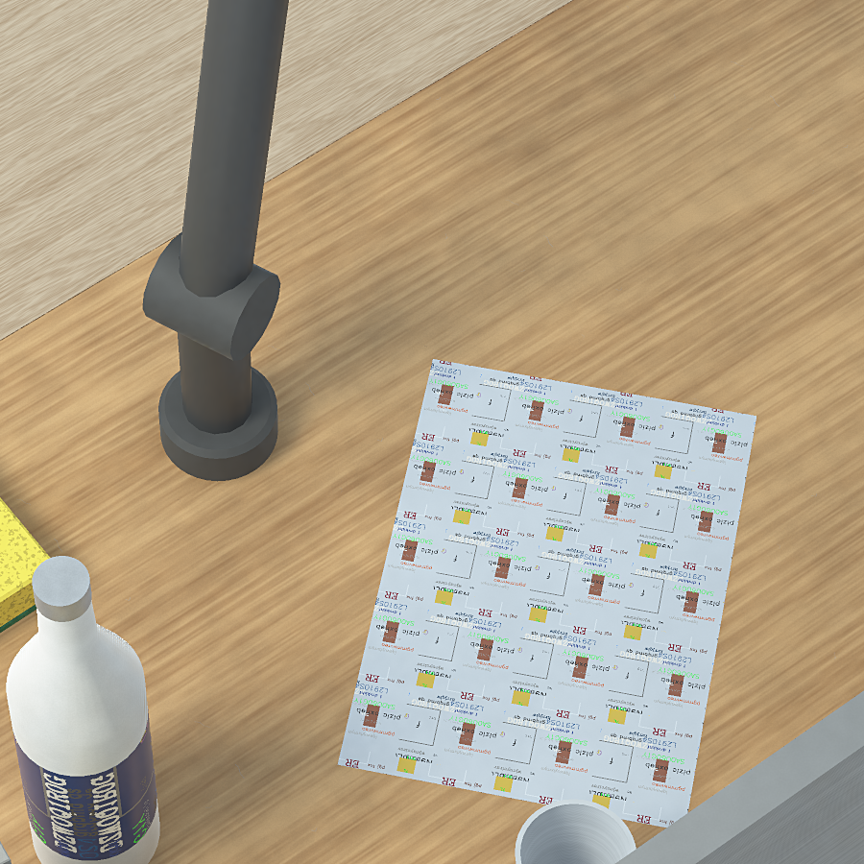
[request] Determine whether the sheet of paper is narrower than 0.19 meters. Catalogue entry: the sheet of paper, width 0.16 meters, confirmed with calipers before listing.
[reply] yes
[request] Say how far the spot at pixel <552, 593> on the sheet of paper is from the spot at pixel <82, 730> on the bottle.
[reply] 0.29 meters
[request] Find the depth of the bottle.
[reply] 1.4 meters
